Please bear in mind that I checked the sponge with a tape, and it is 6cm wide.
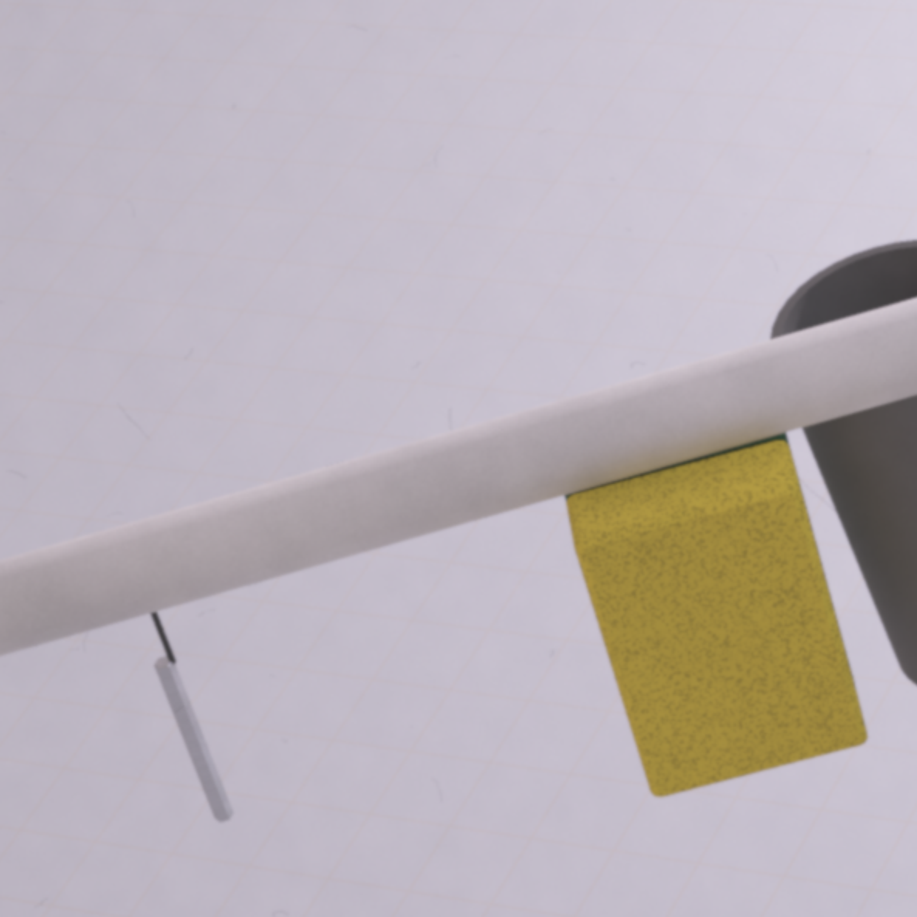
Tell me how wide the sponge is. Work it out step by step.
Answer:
Real size: about 6.0 cm (your figure)
There's nothing to calculate: the width is 6.0 cm.
